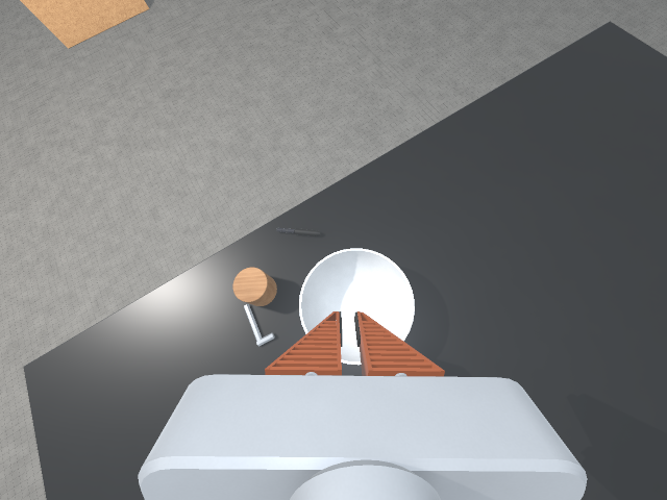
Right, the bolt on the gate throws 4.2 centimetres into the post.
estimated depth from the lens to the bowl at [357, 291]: 40 centimetres
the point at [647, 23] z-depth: 137 centimetres
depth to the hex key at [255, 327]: 40 centimetres
